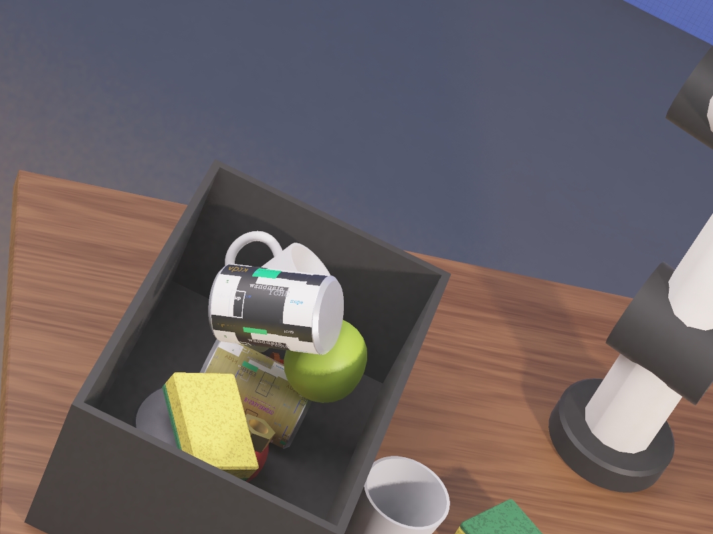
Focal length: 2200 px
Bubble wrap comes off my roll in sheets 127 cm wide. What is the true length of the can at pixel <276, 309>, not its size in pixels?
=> About 13 cm.
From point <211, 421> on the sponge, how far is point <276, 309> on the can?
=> About 12 cm apart.
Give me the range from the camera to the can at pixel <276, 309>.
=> Depth: 202 cm.
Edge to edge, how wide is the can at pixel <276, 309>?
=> It's about 7 cm across.
